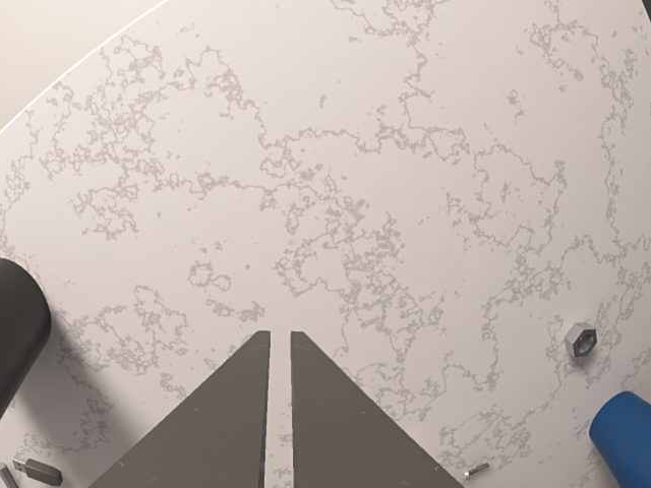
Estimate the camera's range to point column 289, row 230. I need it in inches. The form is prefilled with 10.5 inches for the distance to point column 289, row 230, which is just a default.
7.7 inches
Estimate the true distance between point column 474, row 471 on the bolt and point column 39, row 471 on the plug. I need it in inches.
12.1 inches
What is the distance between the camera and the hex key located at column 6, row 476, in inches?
8.6 inches
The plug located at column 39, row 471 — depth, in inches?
8.5 inches
